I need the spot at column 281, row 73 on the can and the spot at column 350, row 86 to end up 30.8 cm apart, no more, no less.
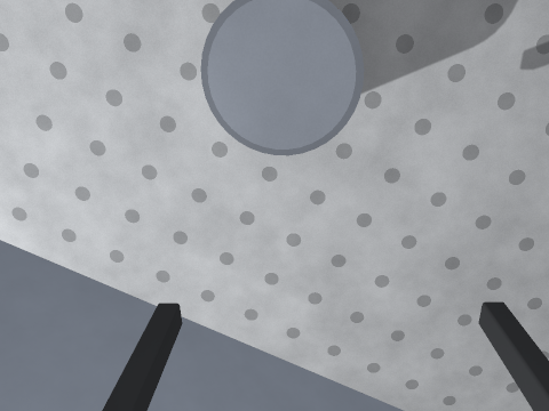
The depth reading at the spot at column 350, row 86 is 18.2 cm.
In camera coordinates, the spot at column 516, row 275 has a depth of 33 cm.
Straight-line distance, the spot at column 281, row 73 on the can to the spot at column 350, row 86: 3.1 cm.
